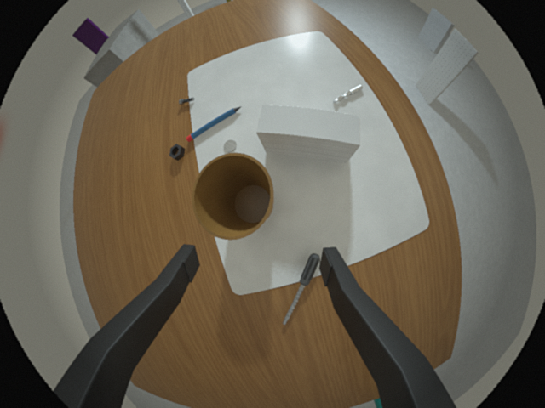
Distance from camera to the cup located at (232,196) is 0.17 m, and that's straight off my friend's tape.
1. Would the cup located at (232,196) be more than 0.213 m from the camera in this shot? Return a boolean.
false
